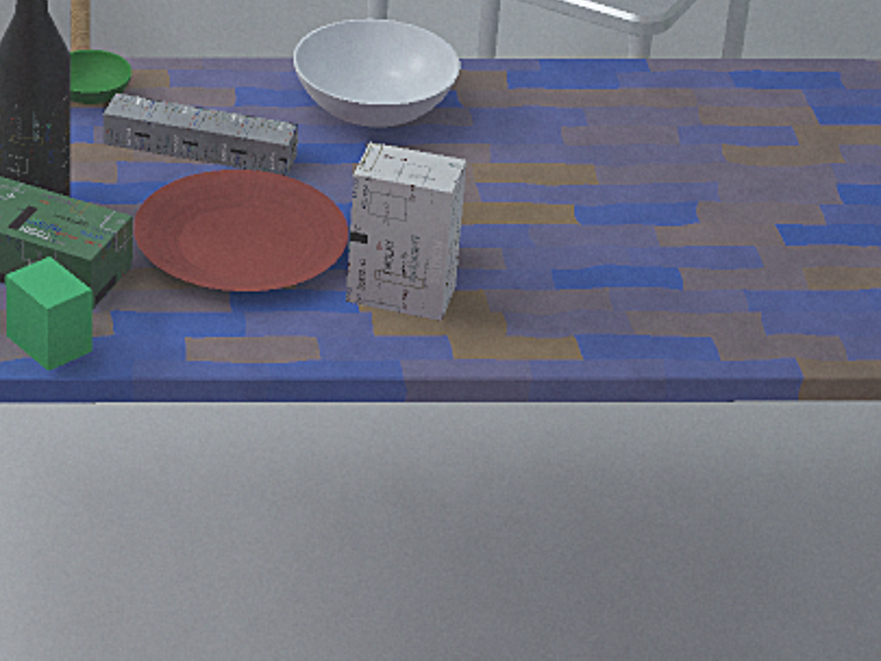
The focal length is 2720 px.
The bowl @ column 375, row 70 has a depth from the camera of 3.04 metres.
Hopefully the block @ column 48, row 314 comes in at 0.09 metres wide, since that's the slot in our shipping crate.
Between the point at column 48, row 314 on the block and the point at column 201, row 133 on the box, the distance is 0.4 metres.
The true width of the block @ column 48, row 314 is 0.08 metres.
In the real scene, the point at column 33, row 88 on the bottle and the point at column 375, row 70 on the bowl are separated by 0.5 metres, point to point.
